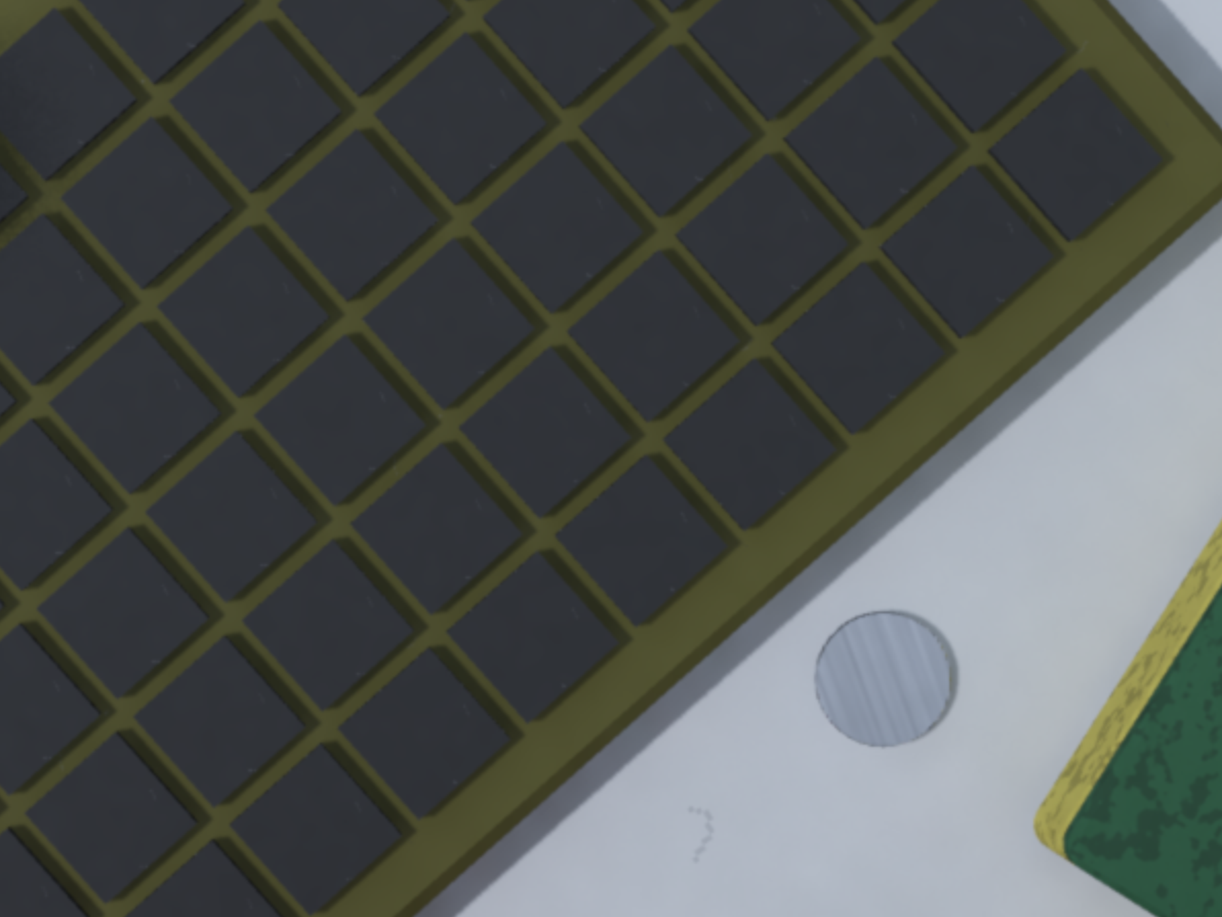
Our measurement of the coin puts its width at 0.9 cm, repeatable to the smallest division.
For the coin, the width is 0.9 cm.
